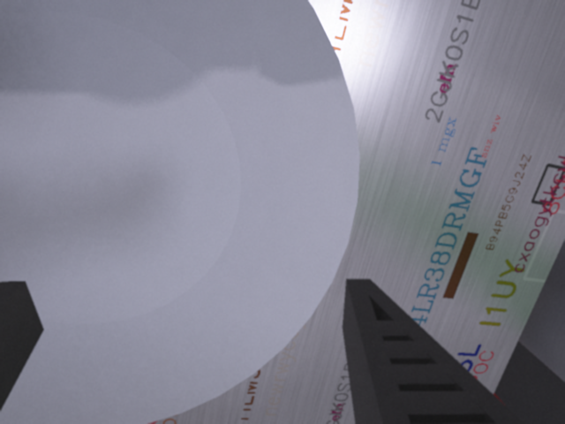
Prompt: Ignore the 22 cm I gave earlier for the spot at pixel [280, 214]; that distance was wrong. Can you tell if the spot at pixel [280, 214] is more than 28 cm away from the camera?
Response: No

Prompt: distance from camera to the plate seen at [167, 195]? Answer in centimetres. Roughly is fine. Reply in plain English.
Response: In camera coordinates, the plate seen at [167, 195] has a depth of 21 cm.

